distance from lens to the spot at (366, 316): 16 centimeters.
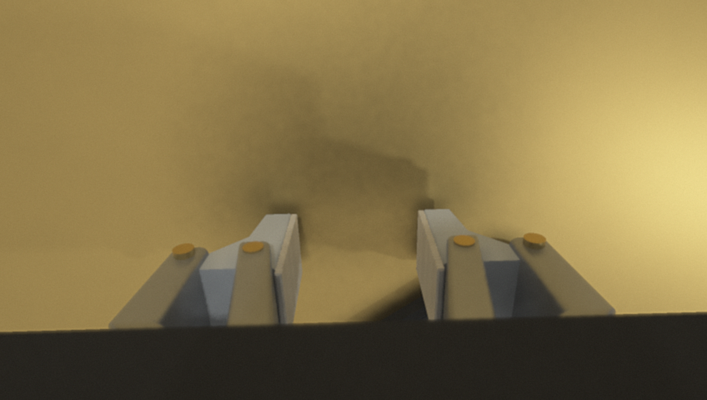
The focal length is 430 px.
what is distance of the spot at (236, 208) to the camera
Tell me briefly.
The spot at (236, 208) sits 14.4 centimeters from the camera.
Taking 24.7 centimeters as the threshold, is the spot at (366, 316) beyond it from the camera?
No
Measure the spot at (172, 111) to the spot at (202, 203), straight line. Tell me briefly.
The straight-line distance between the spot at (172, 111) and the spot at (202, 203) is 3.1 centimeters.
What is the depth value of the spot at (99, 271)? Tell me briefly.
The range from the camera to the spot at (99, 271) is 15.2 centimeters.
